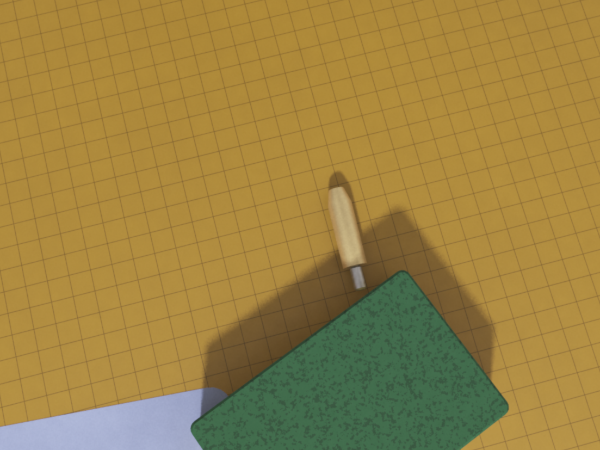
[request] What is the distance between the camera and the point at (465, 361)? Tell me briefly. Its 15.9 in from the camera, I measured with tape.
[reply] The depth is 15.9 in.
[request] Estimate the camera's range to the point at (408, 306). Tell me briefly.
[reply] The camera is 16.1 in from the point at (408, 306).
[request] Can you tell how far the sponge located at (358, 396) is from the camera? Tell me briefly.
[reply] Depth: 15.7 in.
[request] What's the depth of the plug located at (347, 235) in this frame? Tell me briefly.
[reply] The camera is 17.5 in from the plug located at (347, 235).
